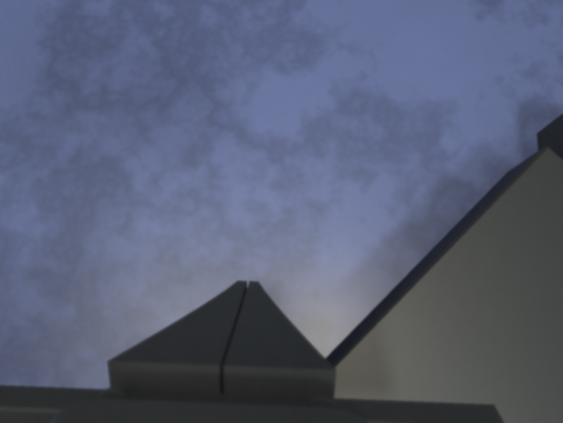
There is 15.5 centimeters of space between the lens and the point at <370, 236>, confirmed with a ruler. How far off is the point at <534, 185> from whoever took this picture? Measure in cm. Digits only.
13.2

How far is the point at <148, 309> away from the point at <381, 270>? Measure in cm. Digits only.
7.5

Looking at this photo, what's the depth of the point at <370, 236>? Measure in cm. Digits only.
15.5

